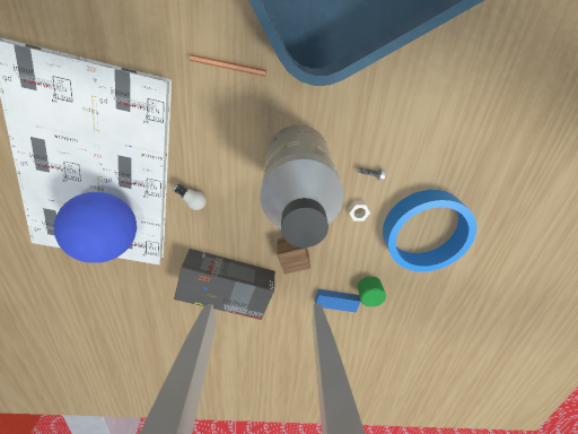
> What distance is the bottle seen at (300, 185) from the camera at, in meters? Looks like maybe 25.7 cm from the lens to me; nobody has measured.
0.211 m.
